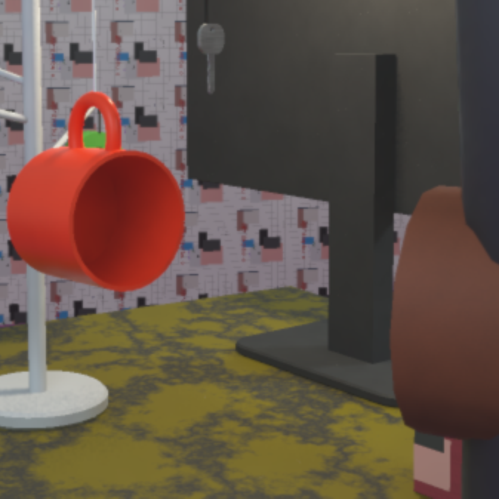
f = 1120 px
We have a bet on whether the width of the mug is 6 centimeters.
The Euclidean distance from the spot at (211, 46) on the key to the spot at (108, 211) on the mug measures 17.8 centimeters.
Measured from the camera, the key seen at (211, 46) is 87.3 centimeters away.
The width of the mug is 11.2 centimeters.
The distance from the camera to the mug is 76.9 centimeters.
